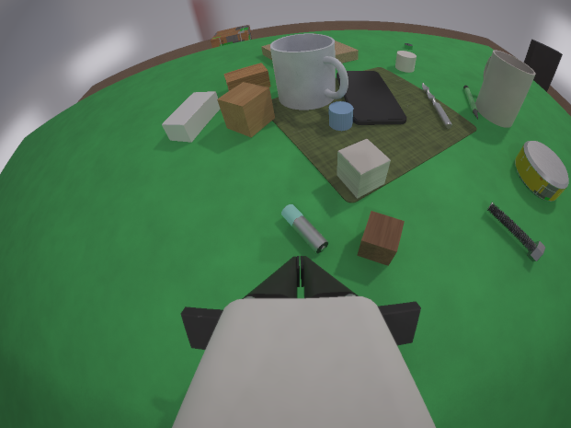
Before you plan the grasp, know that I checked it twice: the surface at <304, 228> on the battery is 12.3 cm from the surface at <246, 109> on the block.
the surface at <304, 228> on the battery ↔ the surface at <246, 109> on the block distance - 12.3 cm.
